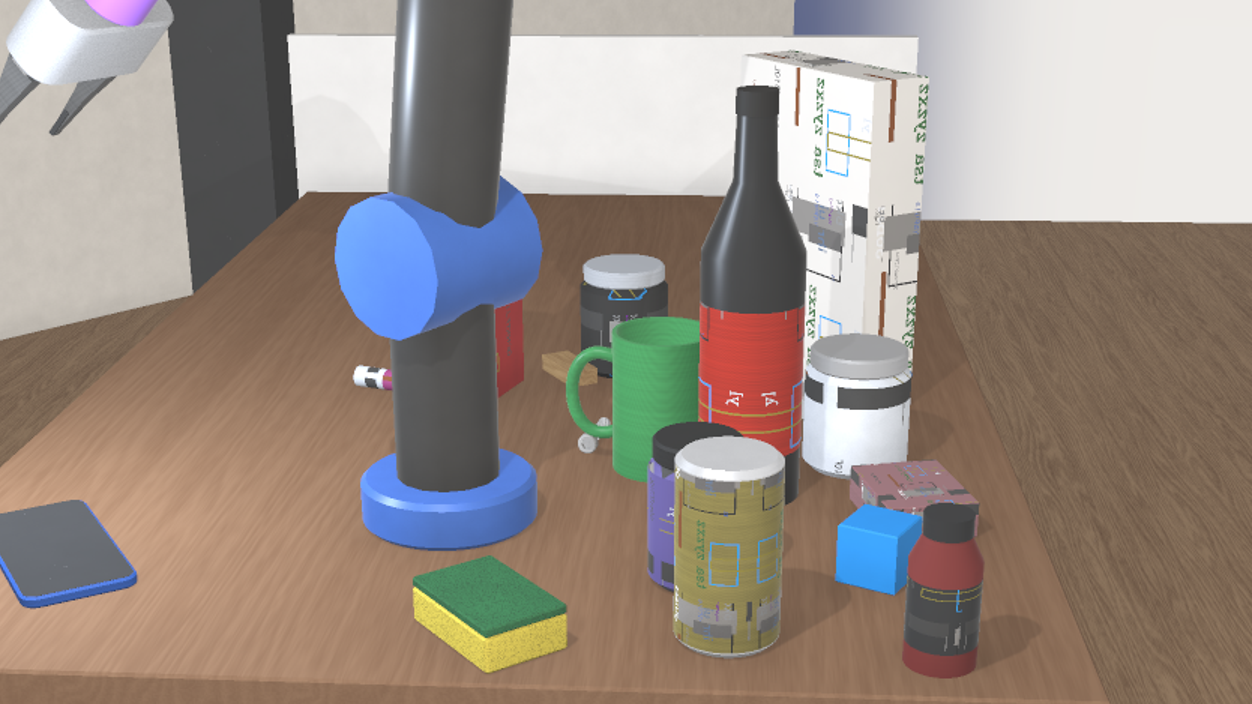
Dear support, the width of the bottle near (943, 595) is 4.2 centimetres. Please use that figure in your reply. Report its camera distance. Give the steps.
Physical size = 4.2 cm (given)
Edges: (907, 588), (981, 593)
Size in pixels = sqrt((981 - 907)^2 + (593 - 588)^2) = 74 px
Focal length ≈ 1690 px
Distance = focal length * physical size / size in pixels = 1690 * 4.2 / 74 = 95.9 cm
